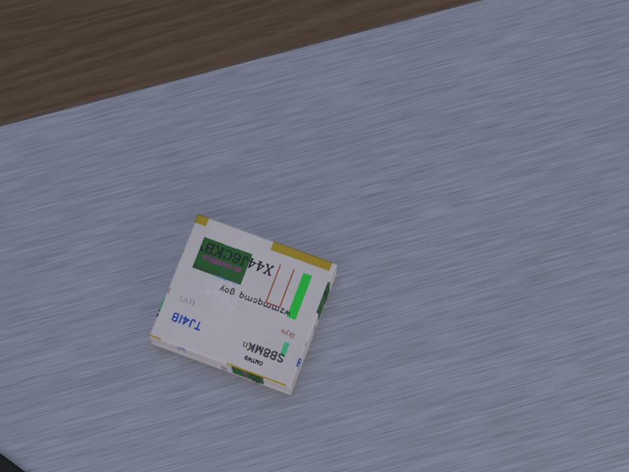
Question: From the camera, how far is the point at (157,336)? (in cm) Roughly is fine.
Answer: 99 cm.

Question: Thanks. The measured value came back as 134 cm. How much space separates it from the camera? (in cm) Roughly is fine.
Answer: 134 cm.

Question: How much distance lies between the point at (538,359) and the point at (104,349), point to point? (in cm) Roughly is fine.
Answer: 34 cm.

